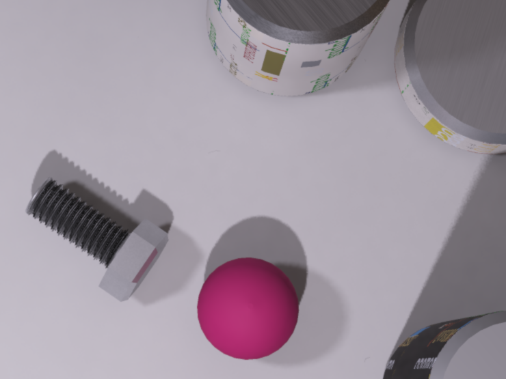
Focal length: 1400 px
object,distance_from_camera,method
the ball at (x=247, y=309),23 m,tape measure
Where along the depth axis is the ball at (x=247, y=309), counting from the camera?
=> Roughly 22.7 inches. The 23 m figure must have the wrong number or unit.
